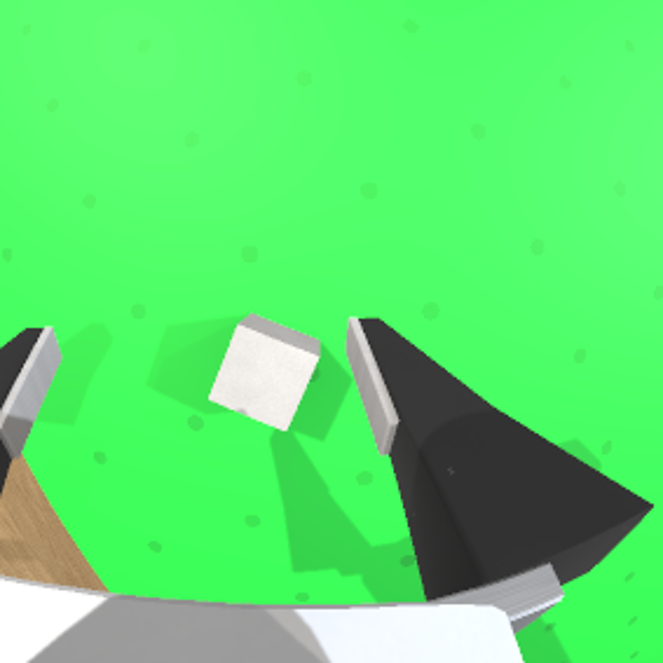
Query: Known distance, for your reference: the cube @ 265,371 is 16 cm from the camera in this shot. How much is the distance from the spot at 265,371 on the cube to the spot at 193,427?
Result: 6.1 cm
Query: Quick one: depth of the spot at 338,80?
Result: 17.1 cm
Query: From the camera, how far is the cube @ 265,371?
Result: 16 cm
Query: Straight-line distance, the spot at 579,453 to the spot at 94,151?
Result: 28 cm
